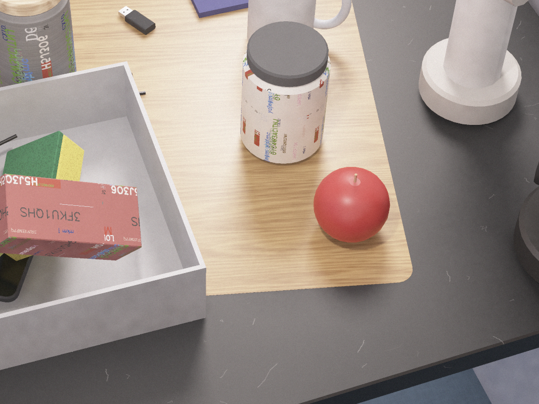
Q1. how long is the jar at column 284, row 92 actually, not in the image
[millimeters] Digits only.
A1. 138

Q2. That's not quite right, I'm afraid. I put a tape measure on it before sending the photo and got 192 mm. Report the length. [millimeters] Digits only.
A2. 192

